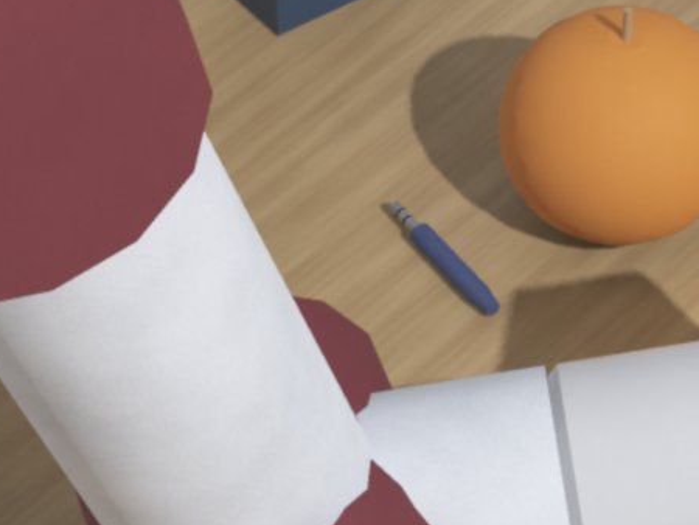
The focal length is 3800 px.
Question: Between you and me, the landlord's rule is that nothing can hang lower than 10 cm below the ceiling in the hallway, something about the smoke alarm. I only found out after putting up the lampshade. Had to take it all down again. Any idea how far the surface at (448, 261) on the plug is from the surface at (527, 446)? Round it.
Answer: They're about 19 cm apart.

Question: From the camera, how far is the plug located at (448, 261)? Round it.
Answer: It's 106 cm away.

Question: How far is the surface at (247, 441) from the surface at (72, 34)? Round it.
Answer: About 17 cm apart.

